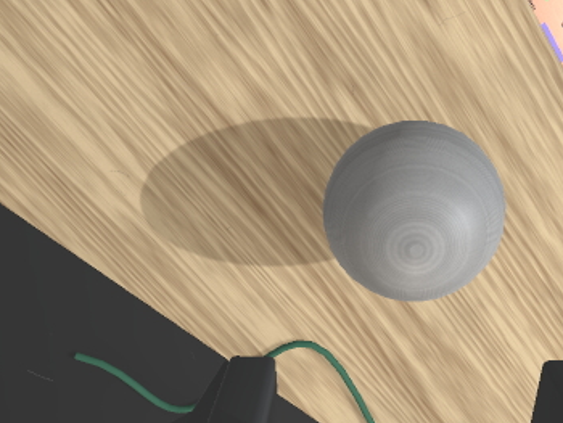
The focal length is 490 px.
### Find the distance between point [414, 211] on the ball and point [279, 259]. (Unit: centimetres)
10.1

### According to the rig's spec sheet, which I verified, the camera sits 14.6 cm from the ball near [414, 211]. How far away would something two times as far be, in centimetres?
29.2

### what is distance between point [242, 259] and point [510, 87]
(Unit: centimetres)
14

